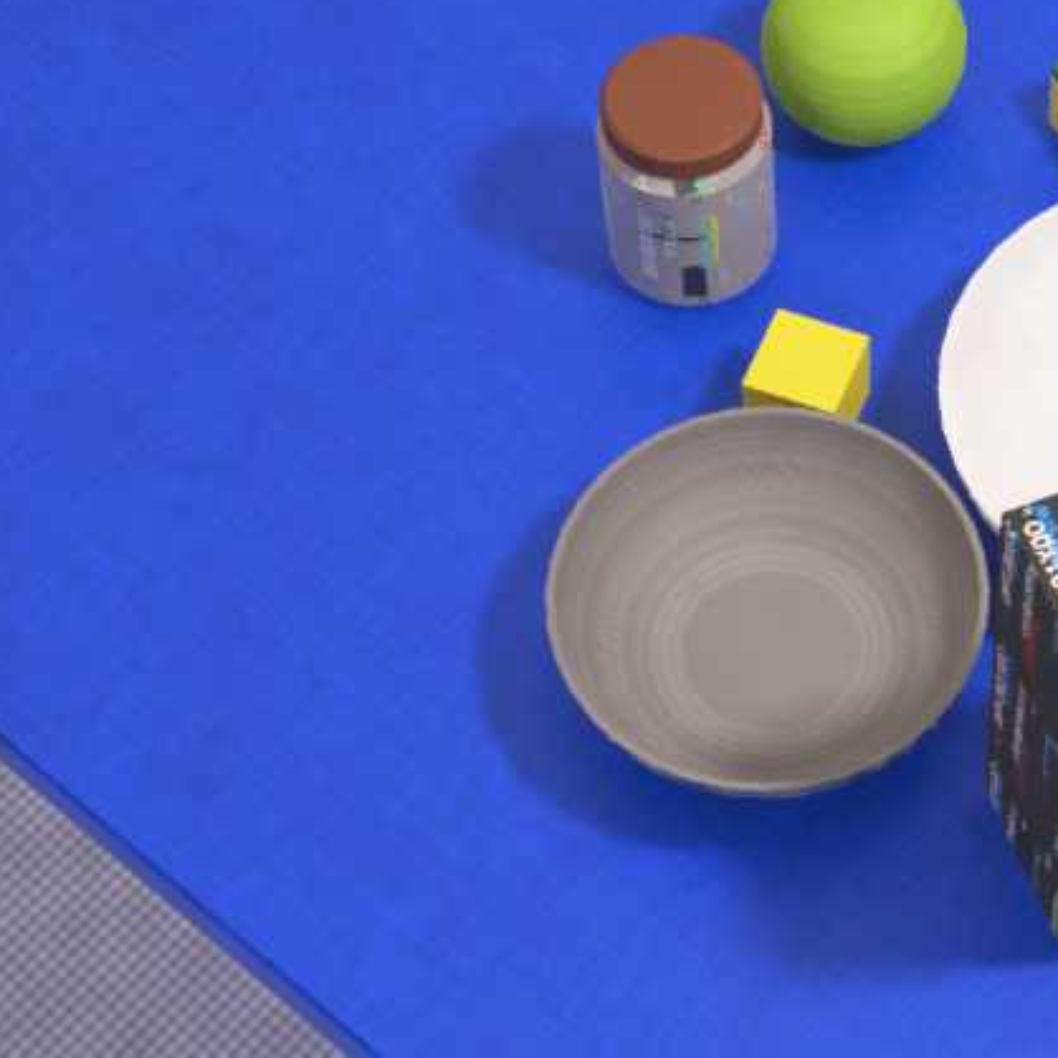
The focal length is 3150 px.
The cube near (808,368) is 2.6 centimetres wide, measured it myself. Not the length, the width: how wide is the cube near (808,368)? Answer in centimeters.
2.6 centimeters

